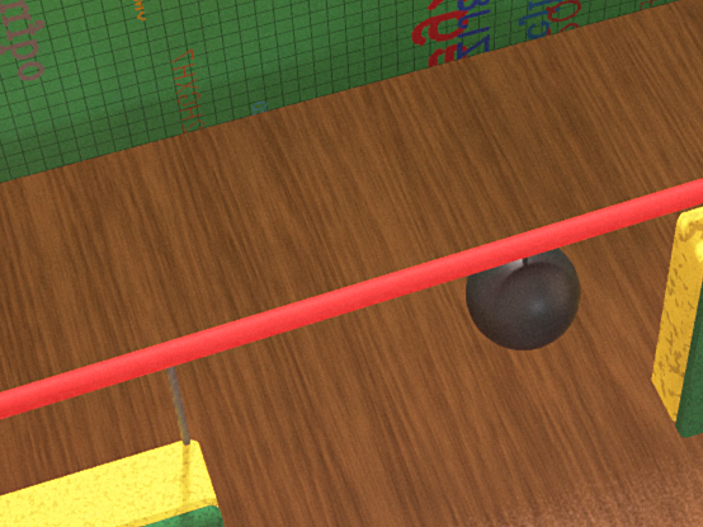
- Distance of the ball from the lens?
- About 542 millimetres from the camera.
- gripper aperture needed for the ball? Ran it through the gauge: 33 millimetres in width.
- No need to estimate: it's 33 millimetres.
